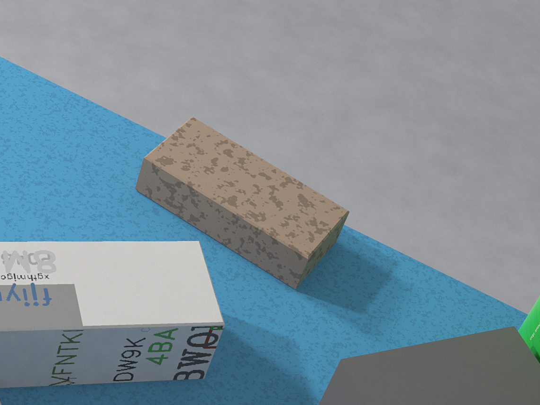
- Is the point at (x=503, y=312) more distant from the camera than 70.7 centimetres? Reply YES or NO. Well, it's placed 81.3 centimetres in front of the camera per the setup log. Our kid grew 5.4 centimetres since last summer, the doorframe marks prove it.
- YES
